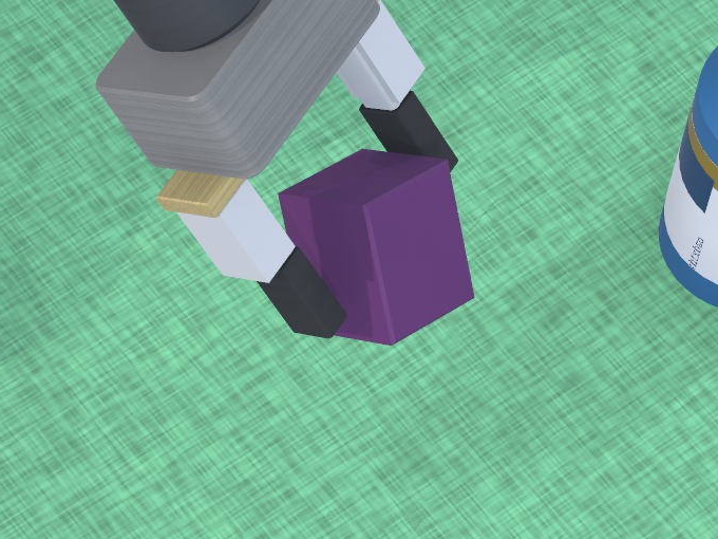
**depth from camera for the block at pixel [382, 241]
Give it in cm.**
104.9

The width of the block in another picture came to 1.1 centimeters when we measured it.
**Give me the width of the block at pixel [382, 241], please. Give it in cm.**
4.5

